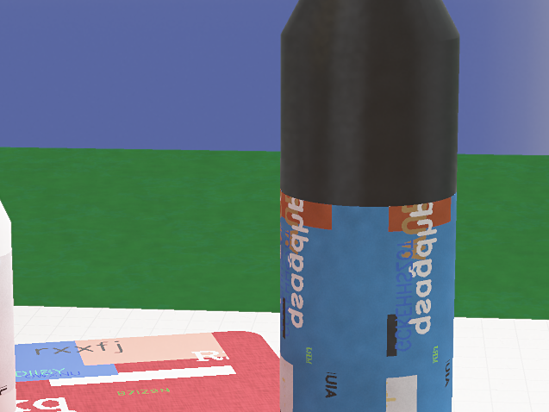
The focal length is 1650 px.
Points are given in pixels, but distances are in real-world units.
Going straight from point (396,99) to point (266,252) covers 3.22 meters.
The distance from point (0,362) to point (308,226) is 0.24 meters.
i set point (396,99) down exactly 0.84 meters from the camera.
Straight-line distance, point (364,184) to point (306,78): 0.06 meters.
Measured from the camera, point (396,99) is 0.84 meters away.
